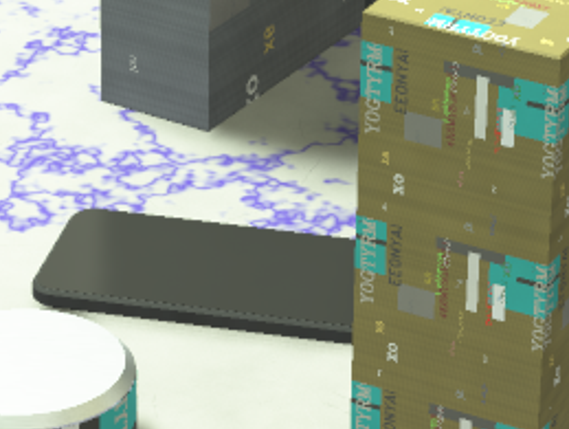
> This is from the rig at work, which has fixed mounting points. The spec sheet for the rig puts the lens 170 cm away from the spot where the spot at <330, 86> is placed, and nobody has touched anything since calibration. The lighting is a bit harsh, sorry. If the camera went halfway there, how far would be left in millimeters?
That comes to 850 mm.
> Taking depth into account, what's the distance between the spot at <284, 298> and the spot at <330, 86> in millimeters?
237 mm
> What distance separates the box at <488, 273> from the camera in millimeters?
1223 mm.
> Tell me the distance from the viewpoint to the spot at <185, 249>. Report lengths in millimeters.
1525 mm.
